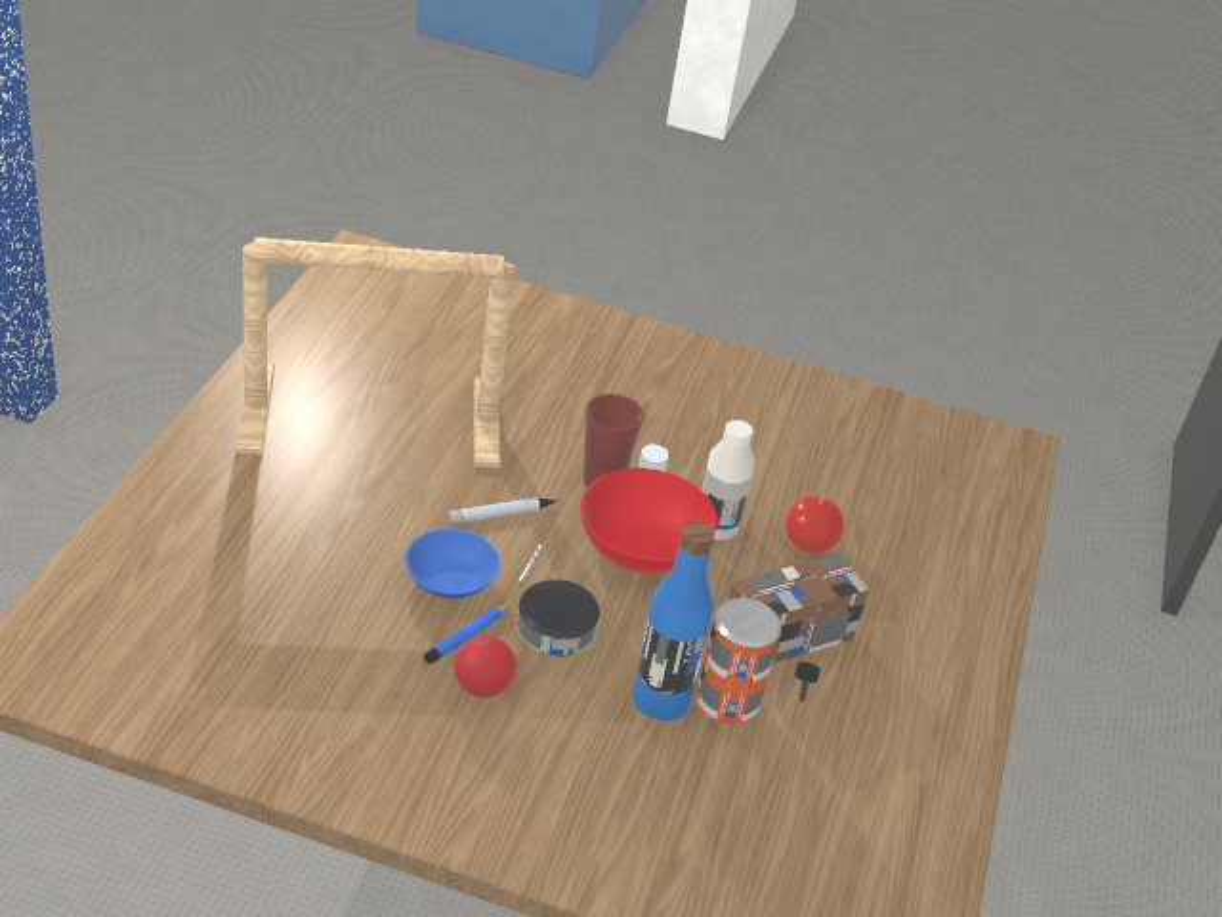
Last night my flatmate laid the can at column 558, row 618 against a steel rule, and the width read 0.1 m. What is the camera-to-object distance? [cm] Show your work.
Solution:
Physical size ≈ 10.0 cm (from the question)
Endpoints: (518, 617), (598, 617)
Apparent size = 598 - 518 = 80 px
Focal length ≈ 1680 px
Depth = focal length · physical size / apparent size = 1680 · 10.0 / 80 = 210.0 cm
